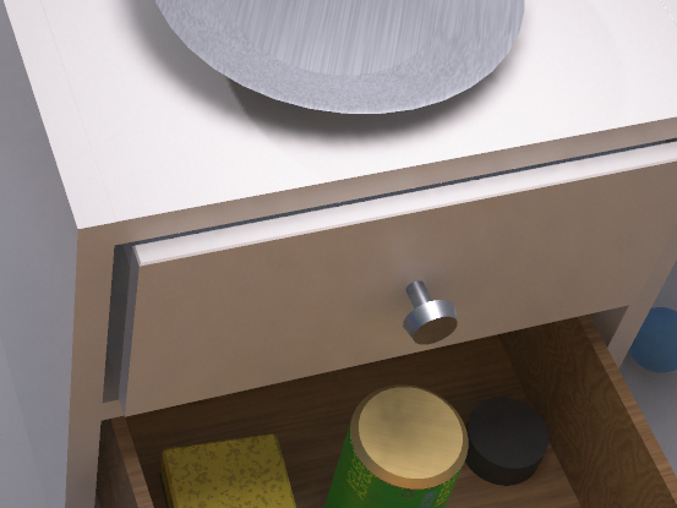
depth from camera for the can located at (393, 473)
88.3 cm
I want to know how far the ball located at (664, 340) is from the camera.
109.6 cm
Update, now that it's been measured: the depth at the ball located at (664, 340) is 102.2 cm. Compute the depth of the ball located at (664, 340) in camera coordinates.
102.2 cm
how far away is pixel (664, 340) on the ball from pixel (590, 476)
12.2 cm
